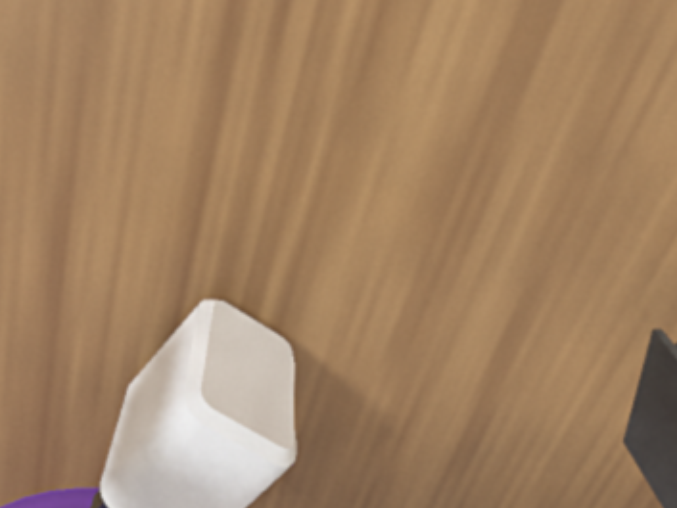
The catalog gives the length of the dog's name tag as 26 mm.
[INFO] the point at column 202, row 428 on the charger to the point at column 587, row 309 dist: 87 mm
